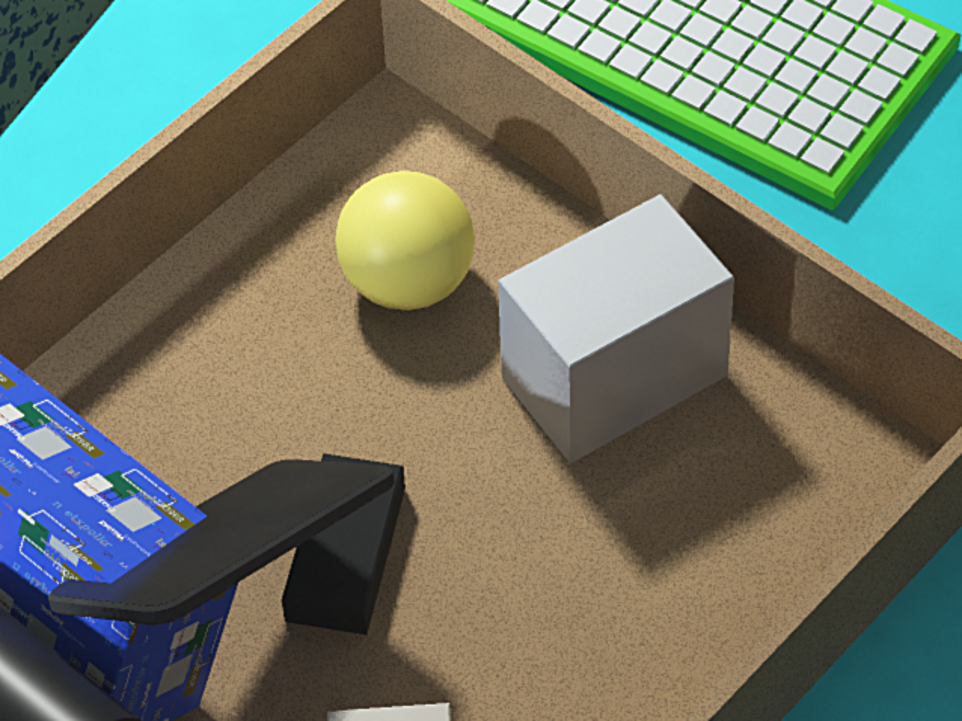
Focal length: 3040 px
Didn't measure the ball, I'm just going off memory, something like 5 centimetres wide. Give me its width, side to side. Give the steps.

Distance: about 144.3 cm
Edge pixels: (343, 271), (466, 209)
Size in the image = sqrt((466 - 343)^2 + (271 - 209)^2) = 138 px
Physical size = distance * size in the image / focal length = 144.3 * 138 / 3040 = 6.6 cm
